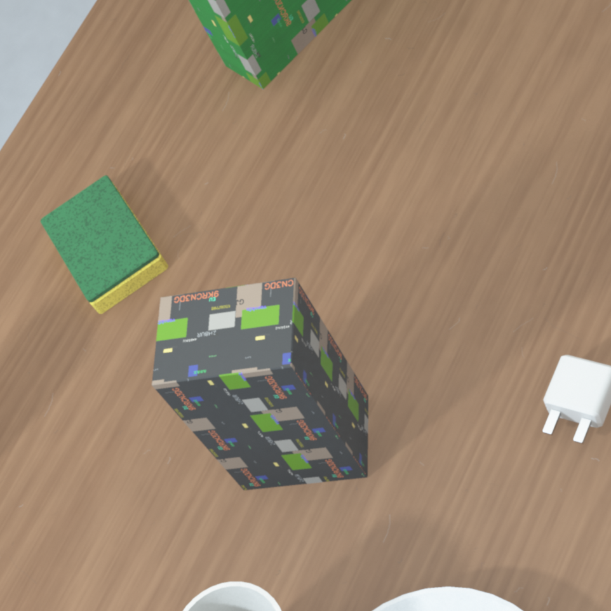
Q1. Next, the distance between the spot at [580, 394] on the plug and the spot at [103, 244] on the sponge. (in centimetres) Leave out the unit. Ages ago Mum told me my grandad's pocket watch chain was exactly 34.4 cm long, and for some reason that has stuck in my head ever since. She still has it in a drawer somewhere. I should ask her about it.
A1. 41.7

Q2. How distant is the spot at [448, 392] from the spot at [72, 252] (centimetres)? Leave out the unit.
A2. 34.4

